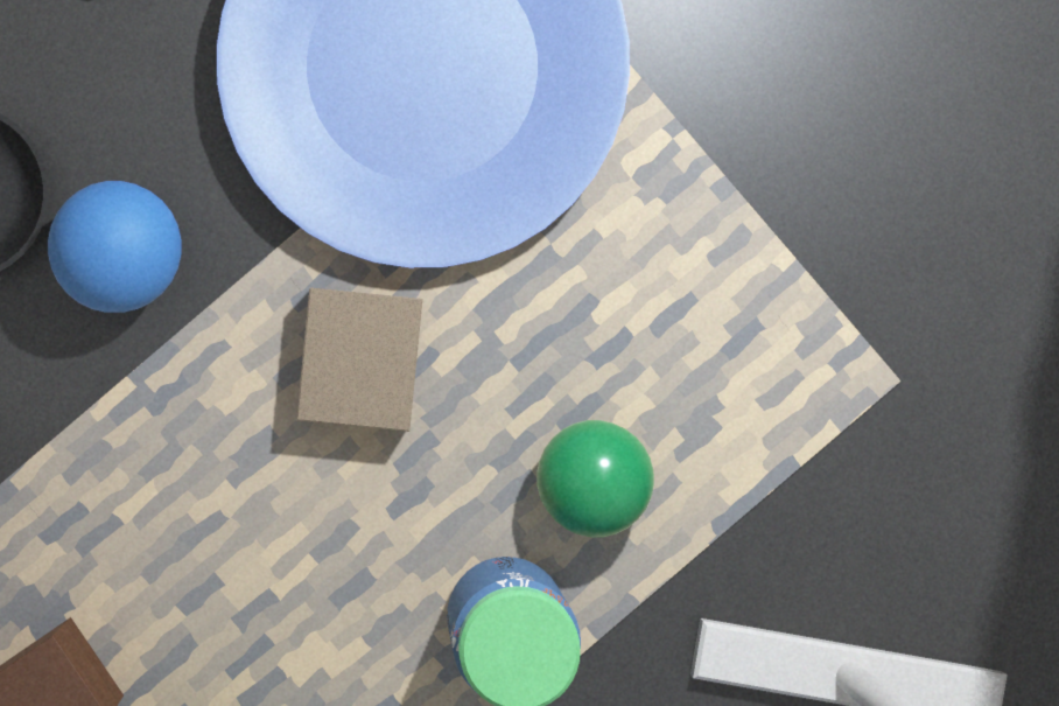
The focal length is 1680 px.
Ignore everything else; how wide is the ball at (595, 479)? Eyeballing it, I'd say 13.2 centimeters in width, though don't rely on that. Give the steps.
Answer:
Depth ≈ 83.6 cm
Edges: (537, 478), (653, 478)
Size in pixels = 653 − 537 = 116 px
Actual size = depth × size in pixels ÷ focal length = 83.6 × 116 ÷ 1680 = 5.8 cm
